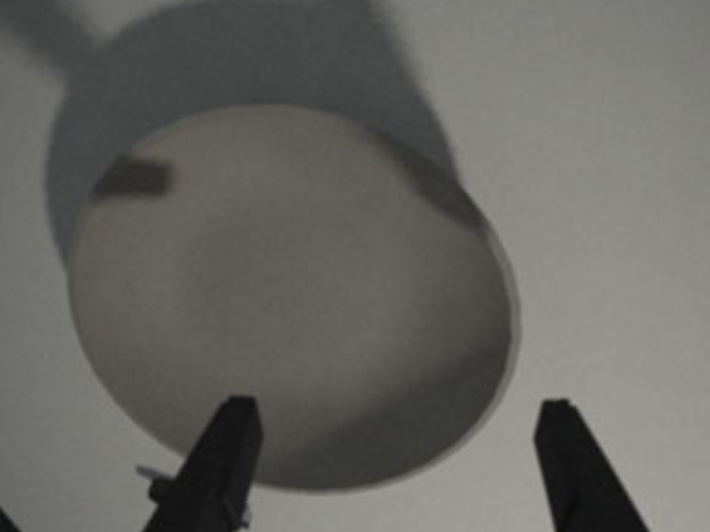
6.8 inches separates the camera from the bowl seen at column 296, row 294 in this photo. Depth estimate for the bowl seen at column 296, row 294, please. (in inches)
6.8 inches
